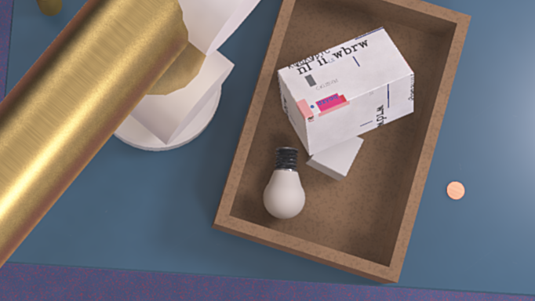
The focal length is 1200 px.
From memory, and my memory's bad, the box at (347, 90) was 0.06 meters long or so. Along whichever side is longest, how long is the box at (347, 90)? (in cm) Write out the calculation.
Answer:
Distance from the camera ≈ 127.0 cm
Opposite edges: (287, 116), (407, 64)
Size in pixels = sqrt((407 - 287)^2 + (116 - 64)^2) = 131 px
True size = distance from the camera * size in pixels / focal length = 127.0 * 131 / 1200 = 13.9 cm
